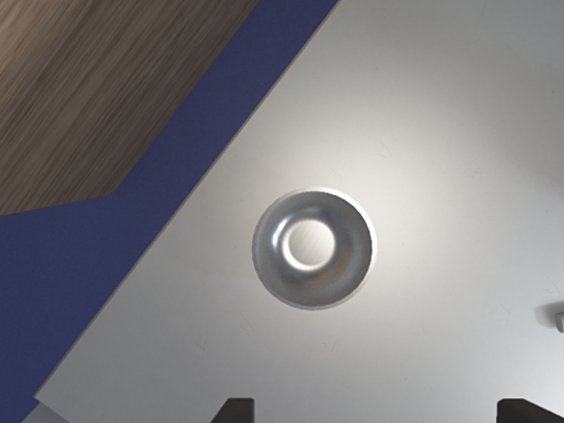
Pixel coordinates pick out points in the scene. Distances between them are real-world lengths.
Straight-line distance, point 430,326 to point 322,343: 0.09m.
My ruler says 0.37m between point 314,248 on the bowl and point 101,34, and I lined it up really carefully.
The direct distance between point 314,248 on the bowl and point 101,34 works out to 0.37m.
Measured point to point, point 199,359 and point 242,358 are 0.04m apart.
